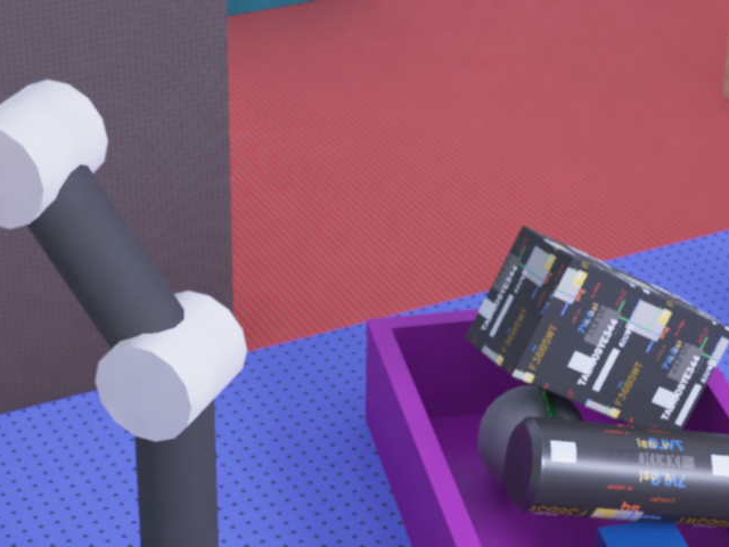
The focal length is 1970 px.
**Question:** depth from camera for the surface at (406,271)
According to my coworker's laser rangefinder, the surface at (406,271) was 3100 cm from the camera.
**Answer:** 3100 cm can't be right. It looks like about 3132 millimeters.

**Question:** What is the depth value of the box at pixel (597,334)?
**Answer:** roughly 1127 millimeters

